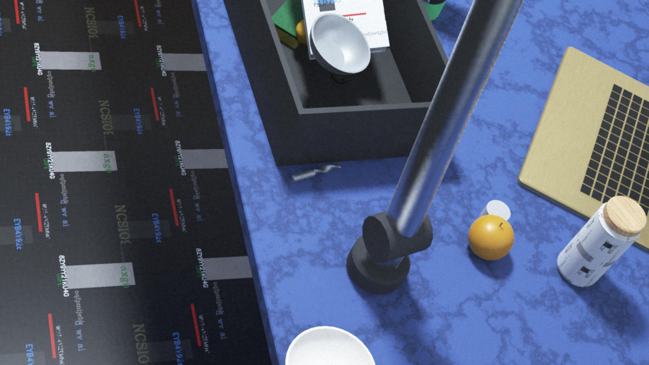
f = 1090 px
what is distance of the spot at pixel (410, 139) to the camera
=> 5.2 ft
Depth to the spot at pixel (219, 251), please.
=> 8.2 ft
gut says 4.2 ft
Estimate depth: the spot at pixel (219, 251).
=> 8.2 ft
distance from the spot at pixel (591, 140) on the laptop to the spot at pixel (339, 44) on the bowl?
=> 1.5 ft
